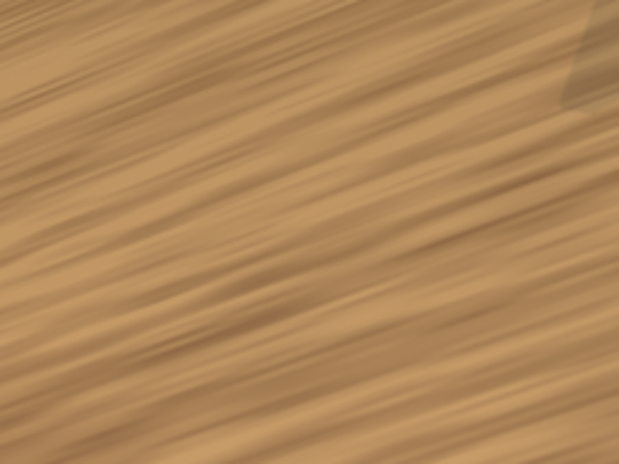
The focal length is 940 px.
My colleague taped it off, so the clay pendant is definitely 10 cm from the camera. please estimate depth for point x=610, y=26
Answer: 23.6 cm.
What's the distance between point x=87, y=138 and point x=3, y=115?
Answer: 2.9 cm.
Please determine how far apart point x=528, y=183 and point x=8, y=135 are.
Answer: 14.6 cm.
